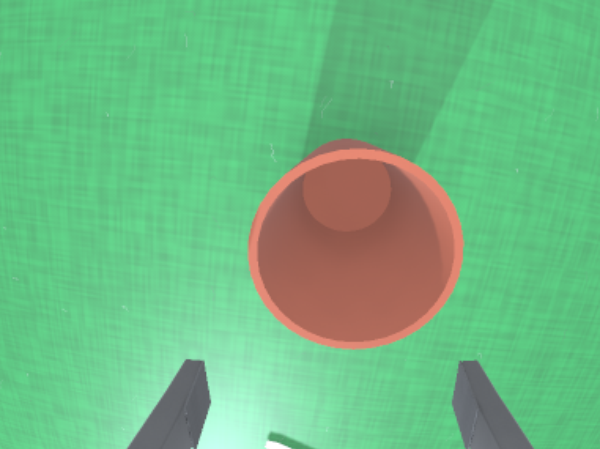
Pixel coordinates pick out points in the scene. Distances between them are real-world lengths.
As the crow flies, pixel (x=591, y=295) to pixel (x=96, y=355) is 30.2 cm.
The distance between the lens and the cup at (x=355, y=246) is 22.1 cm.
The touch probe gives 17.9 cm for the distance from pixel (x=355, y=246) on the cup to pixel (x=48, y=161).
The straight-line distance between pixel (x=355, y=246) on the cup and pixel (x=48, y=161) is 17.9 cm.
